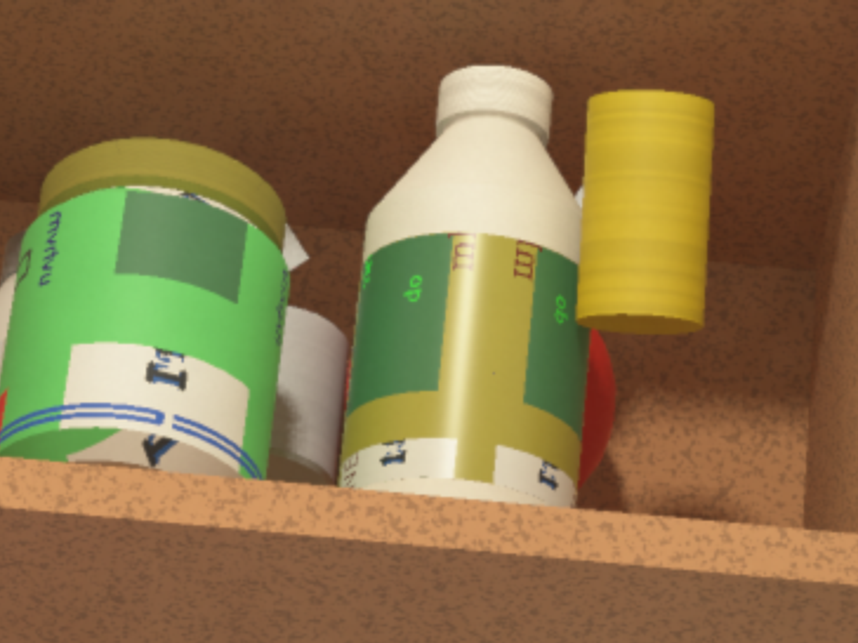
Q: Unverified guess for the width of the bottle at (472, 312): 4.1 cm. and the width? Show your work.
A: Distance from the camera ≈ 106.7 cm
Edges: (362, 271), (575, 290)
Size in pixels = √((575 − 362)² + (290 − 271)²) = 214 px
Focal length ≈ 4160 px
True size = distance from the camera × size in pixels ÷ focal length = 106.7 × 214 ÷ 4160 = 5.5 cm
